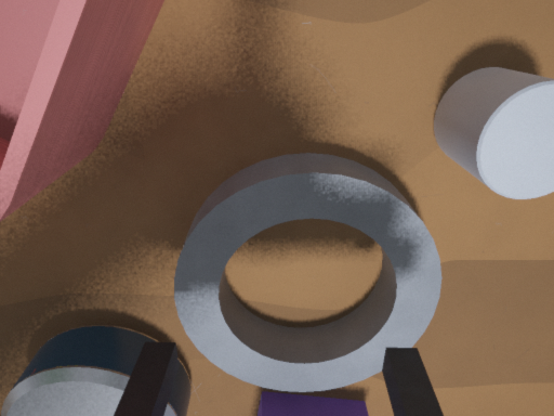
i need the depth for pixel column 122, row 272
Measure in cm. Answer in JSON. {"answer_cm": 19.2}
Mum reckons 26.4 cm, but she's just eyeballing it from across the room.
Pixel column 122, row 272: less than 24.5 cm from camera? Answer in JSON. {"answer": true}
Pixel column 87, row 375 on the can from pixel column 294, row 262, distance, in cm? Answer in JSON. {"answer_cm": 10.4}
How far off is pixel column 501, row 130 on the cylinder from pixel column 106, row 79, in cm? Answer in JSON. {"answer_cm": 12.6}
